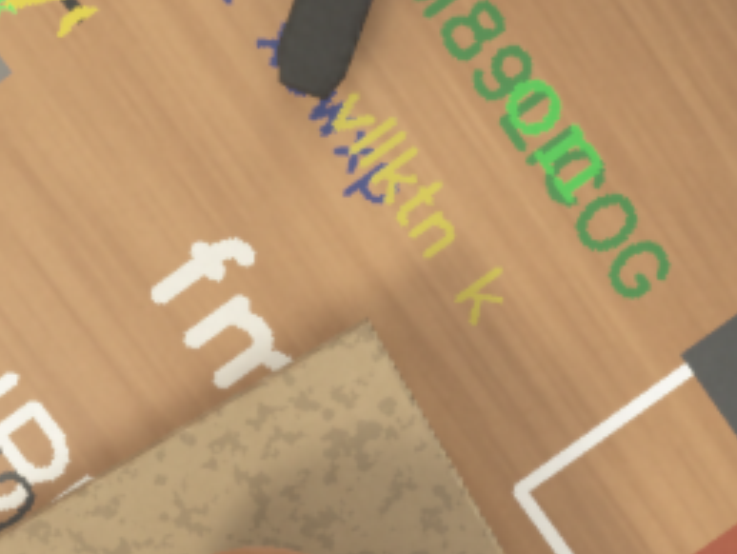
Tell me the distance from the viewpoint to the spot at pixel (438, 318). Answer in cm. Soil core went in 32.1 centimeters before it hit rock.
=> ~27.8 centimeters.
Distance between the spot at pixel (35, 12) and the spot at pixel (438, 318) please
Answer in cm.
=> ~10.6 centimeters.
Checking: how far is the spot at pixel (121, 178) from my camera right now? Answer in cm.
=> ~27.8 centimeters.
